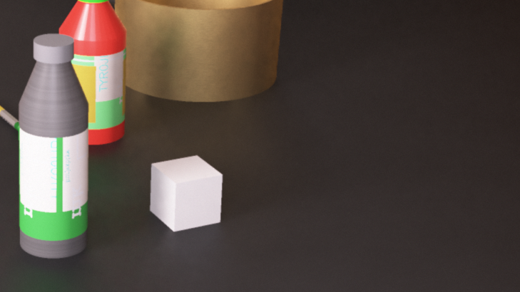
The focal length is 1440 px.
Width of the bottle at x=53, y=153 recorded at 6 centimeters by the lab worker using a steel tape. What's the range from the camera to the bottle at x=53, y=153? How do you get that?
Physical size ≈ 6.0 cm (your figure)
Edge pixels: (19, 146), (88, 146)
Size in the image = 88 - 19 = 69 px
Depth = focal length * physical size / size in the image = 1440 * 6.0 / 69 = 125.2 cm
